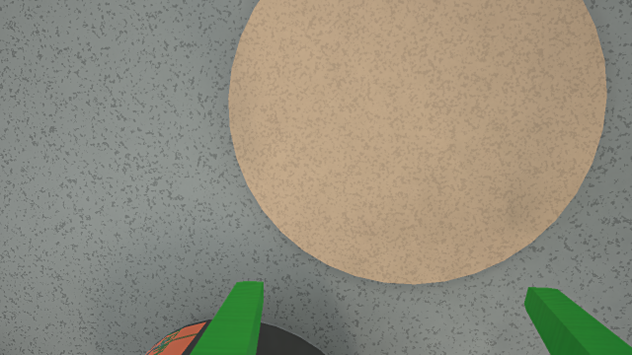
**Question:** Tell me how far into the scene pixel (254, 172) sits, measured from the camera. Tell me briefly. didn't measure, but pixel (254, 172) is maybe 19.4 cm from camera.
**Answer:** 12.7 cm or so.

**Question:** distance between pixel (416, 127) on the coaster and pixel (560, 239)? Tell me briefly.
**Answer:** ~5.1 cm

